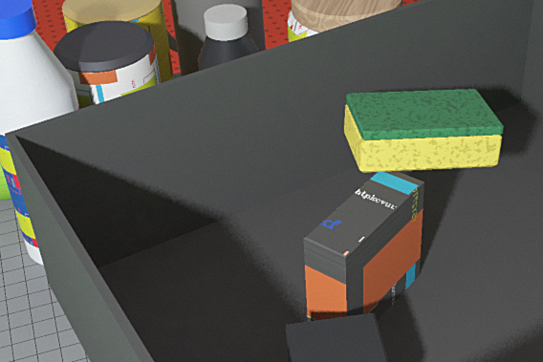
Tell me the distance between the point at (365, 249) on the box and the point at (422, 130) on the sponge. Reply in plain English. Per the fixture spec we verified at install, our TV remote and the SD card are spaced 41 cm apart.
It's about 8.1 cm.
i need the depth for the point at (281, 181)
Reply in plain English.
About 63.4 cm.
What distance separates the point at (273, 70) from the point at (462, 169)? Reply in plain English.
About 17 cm, straight-line.
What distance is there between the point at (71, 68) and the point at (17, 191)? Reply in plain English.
roughly 8.5 cm
